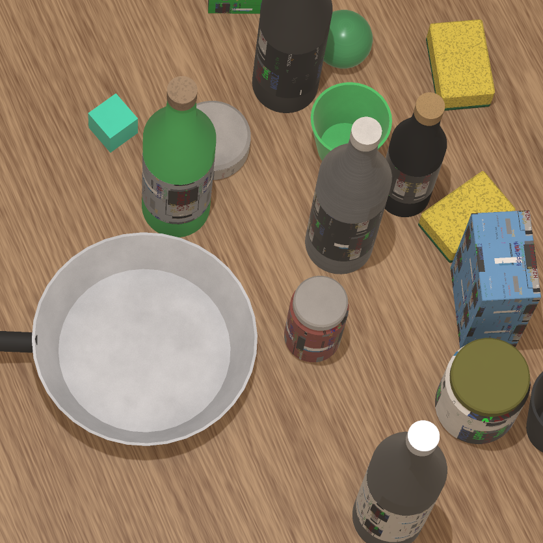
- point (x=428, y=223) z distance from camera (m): 2.4
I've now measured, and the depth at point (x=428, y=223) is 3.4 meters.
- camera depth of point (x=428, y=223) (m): 3.4
